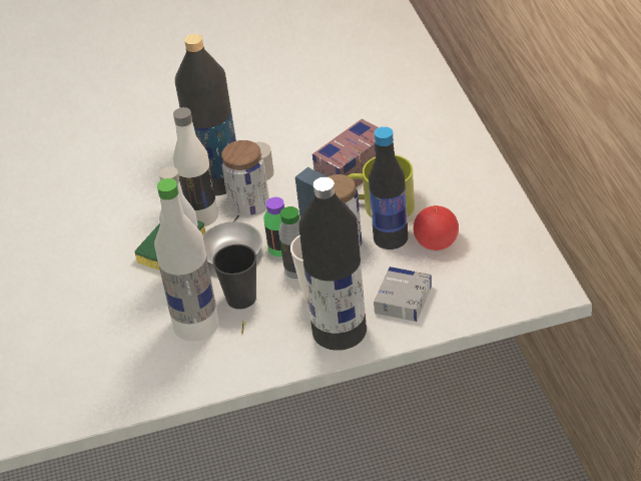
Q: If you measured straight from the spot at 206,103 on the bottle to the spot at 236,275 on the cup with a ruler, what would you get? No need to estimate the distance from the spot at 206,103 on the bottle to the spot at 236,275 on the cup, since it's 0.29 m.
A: You said it's 0.29 m.
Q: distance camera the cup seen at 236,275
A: It's 1.99 m away.
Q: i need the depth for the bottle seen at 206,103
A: 2.11 m.
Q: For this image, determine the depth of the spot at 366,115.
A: Depth: 2.36 m.
